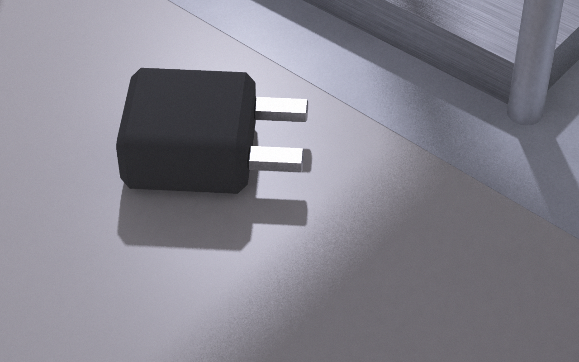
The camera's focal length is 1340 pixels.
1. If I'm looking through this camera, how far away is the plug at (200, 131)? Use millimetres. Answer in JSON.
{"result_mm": 400}
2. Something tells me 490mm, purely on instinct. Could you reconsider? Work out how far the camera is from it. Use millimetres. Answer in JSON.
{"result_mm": 400}
